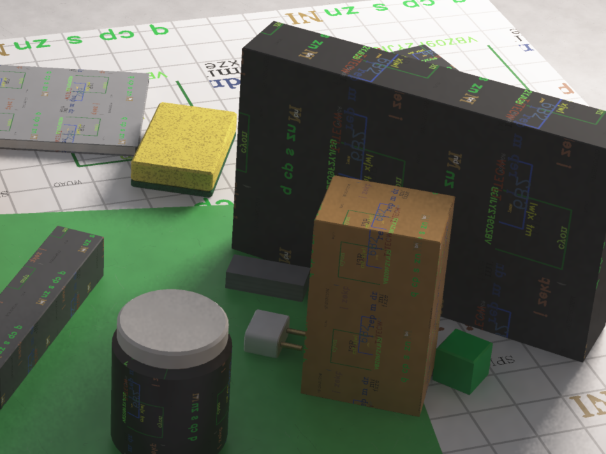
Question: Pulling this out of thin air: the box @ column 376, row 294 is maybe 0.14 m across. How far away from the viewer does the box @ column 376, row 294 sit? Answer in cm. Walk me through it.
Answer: Physical size ≈ 10.0 cm
Edge pixels: (309, 287), (442, 304)
Size in pixels = √((442 - 309)² + (304 - 287)²) = 134 px
Focal length ≈ 1900 px
Depth = focal length · physical size / size in pixels = 1900 · 10.0 / 134 = 141.8 cm
